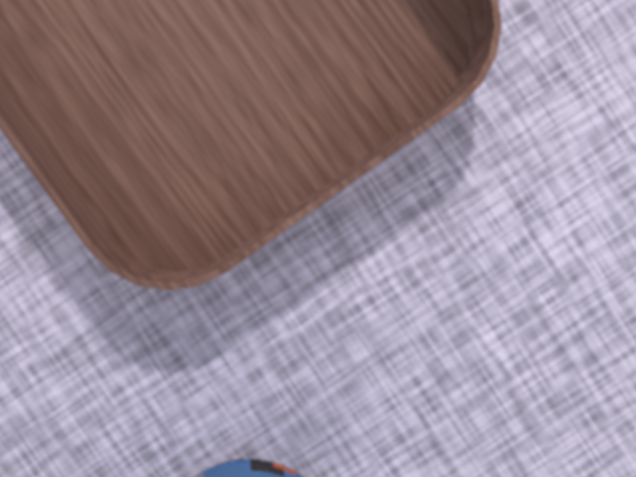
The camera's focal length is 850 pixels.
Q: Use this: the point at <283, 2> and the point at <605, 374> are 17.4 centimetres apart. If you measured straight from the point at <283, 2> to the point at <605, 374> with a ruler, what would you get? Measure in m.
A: 0.174 m
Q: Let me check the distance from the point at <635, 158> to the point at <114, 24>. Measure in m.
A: 0.188 m
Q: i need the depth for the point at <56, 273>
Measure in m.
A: 0.295 m
